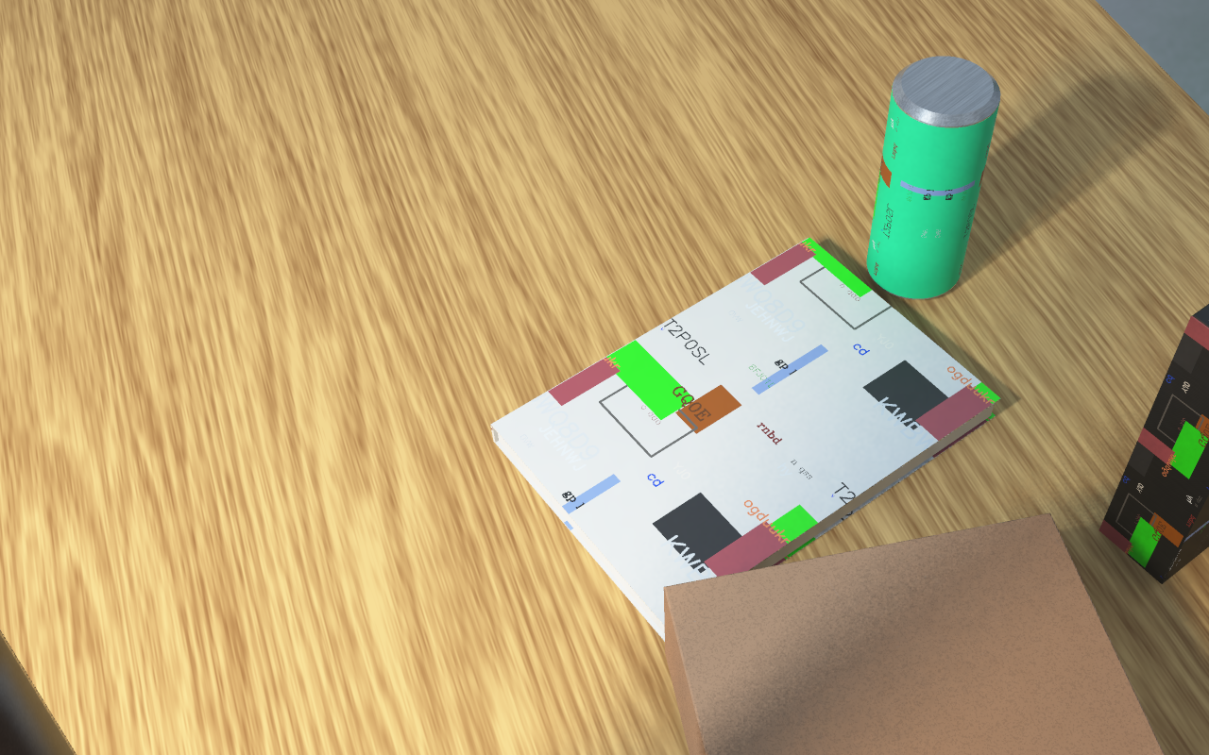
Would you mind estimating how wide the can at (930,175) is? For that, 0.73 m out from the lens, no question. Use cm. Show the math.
Depth ≈ 73.0 cm (your figure)
Endpoints: (881, 166), (979, 188)
Size in pixels = √((979 − 881)² + (188 − 166)²) = 100 px
Focal length ≈ 1390 px
True size = depth × size in pixels / focal length = 73.0 × 100 / 1390 = 5.3 cm
